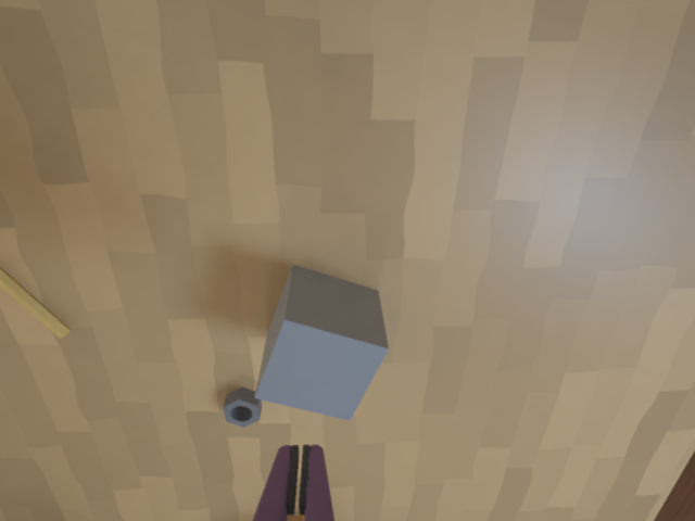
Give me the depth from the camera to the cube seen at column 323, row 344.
6 inches.
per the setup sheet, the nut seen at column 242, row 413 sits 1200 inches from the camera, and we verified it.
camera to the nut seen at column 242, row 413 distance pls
It looks closer to 8.5 inches, so I'd double-check that 1200 inches.
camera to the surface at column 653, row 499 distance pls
10.5 inches.
